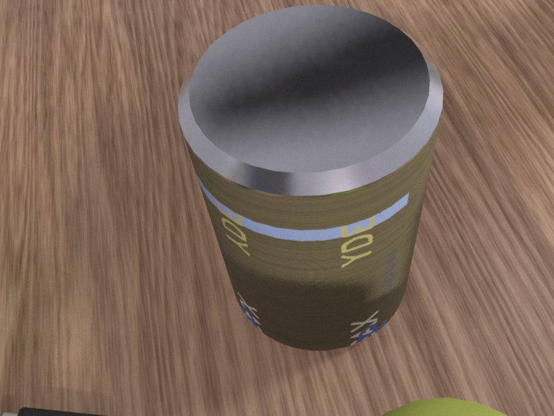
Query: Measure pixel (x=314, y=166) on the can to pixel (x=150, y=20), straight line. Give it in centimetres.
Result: 26
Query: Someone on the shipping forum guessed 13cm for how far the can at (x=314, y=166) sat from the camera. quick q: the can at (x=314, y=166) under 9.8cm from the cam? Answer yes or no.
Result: no
